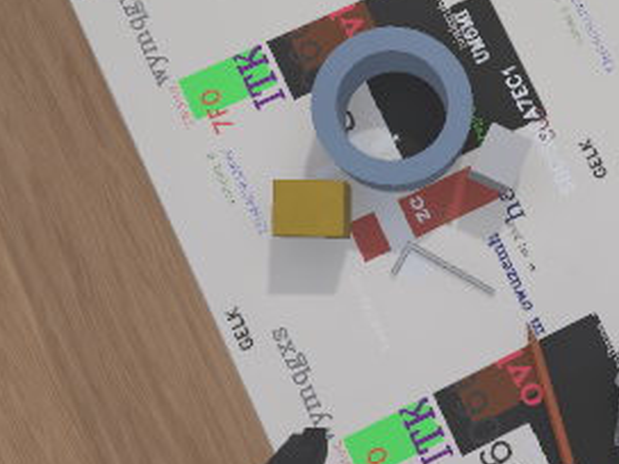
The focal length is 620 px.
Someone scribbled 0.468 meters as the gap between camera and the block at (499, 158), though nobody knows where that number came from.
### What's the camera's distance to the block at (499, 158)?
0.403 meters

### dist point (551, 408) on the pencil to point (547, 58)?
0.262 meters

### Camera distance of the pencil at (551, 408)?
0.42 meters

